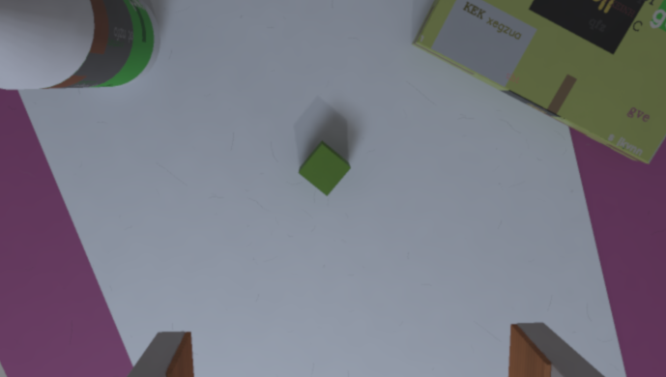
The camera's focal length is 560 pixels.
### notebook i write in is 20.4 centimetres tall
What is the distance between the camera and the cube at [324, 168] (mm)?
Its depth is about 371 mm.

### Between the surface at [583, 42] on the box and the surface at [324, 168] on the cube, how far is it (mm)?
About 183 mm apart.

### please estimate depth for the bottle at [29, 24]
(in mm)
Estimated at 225 mm.

